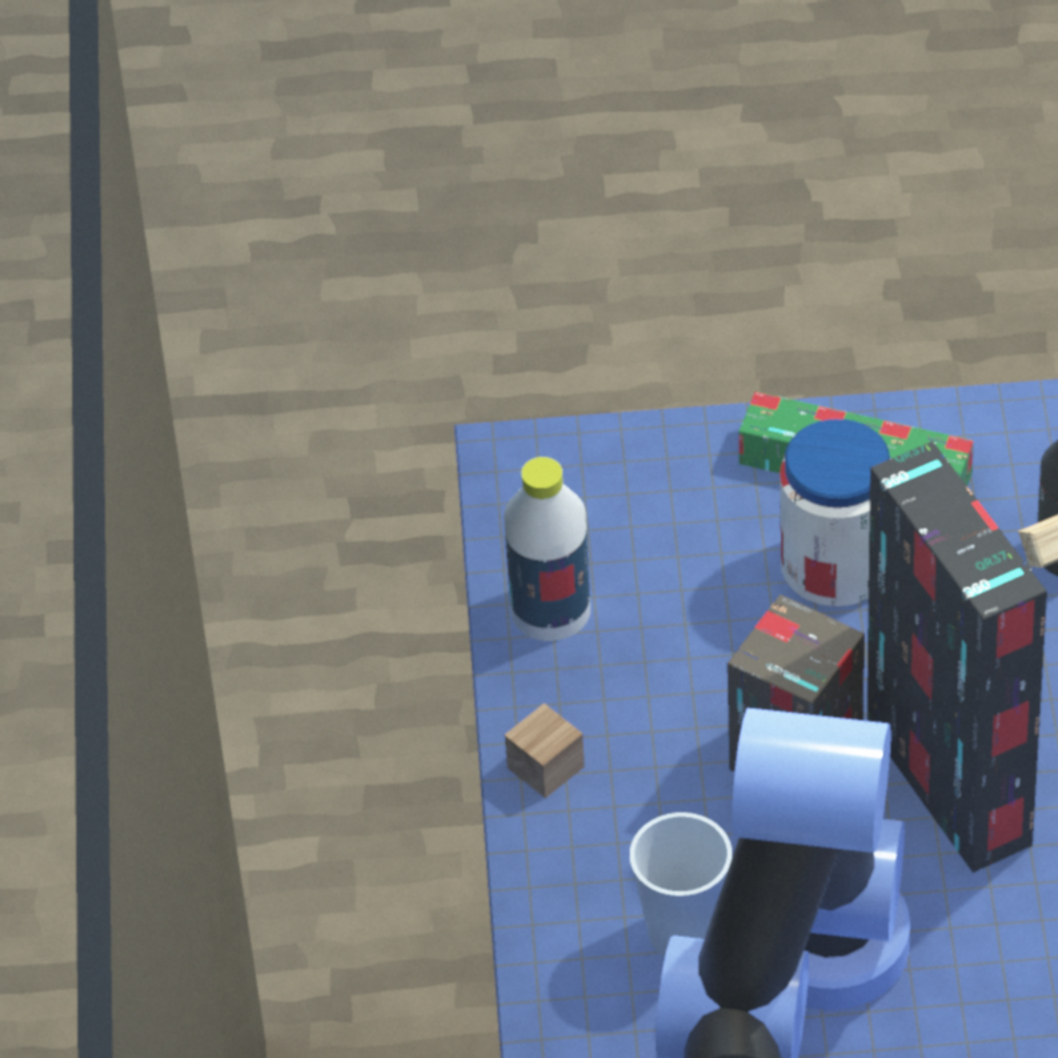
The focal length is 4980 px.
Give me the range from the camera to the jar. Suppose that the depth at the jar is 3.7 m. 3.7 m.
